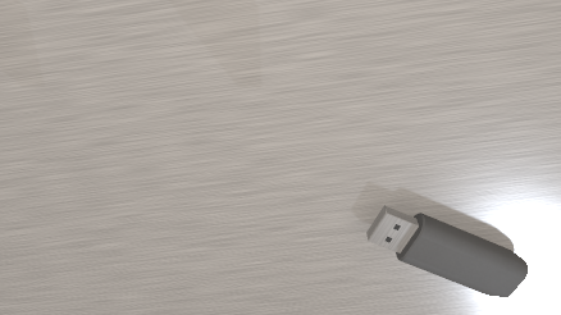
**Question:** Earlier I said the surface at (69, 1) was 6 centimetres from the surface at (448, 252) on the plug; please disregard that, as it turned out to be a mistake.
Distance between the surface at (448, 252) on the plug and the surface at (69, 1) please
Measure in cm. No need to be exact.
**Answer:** 13 centimetres

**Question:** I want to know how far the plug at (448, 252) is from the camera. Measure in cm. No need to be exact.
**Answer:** 17 centimetres

